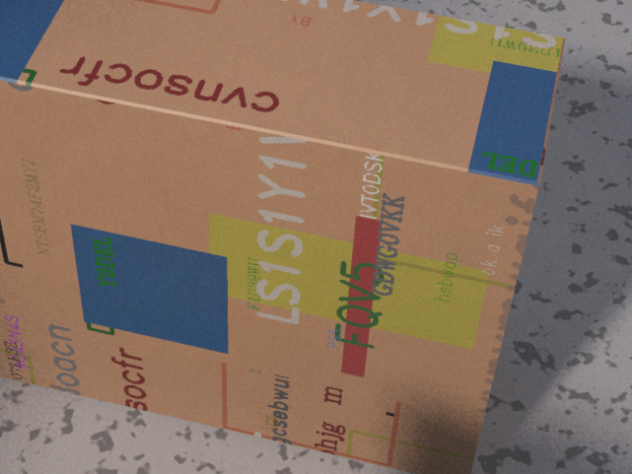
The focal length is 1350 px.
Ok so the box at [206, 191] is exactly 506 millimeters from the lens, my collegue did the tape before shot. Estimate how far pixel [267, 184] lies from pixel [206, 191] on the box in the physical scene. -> ~26 millimeters
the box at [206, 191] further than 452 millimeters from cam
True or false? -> true
